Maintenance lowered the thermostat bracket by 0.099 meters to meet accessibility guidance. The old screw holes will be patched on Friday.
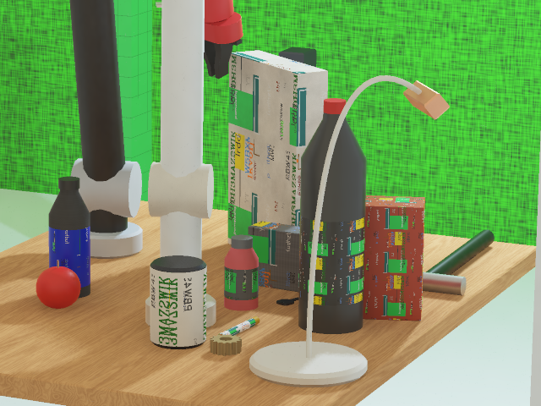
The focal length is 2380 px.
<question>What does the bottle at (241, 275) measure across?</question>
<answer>0.05 meters</answer>
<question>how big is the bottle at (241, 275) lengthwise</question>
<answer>0.1 meters</answer>
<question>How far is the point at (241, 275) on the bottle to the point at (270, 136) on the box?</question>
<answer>0.31 meters</answer>
